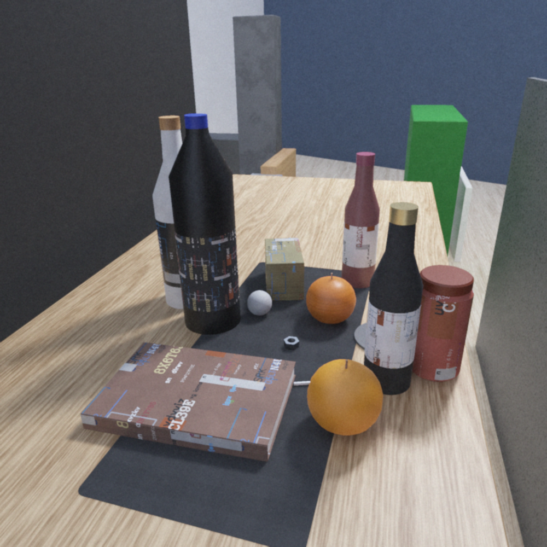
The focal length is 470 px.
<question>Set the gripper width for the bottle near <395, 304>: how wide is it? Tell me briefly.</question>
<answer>In reality, the bottle near <395, 304> is 5.8 cm wide.</answer>
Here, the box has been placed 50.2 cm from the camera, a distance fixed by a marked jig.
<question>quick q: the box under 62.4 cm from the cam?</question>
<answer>yes</answer>
